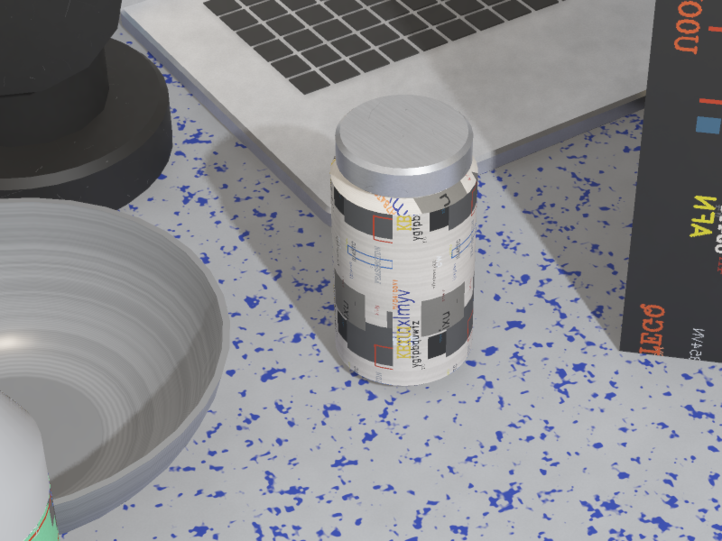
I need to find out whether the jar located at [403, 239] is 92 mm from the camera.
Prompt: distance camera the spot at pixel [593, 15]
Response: The camera sees the spot at pixel [593, 15] at a depth of 1009 mm.

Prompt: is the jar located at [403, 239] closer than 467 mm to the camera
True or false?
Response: False

